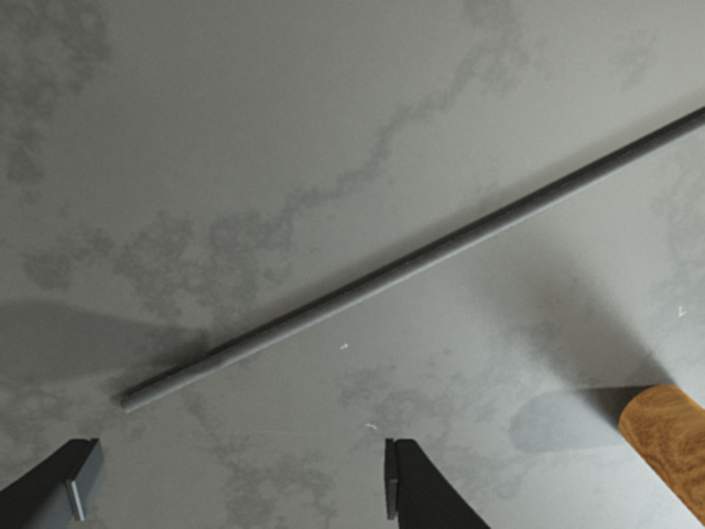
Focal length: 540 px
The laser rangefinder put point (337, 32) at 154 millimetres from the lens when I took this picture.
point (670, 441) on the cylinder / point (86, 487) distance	214 millimetres.
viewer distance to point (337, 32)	154 millimetres.
